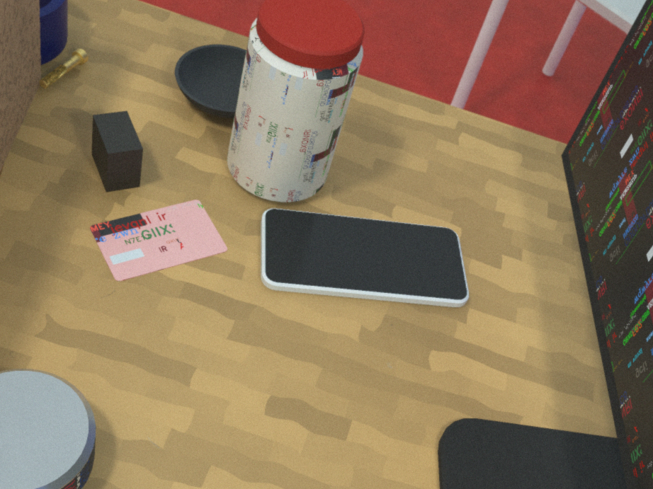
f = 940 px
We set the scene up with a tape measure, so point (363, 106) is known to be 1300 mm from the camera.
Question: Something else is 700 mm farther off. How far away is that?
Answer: That comes to 2000 mm.

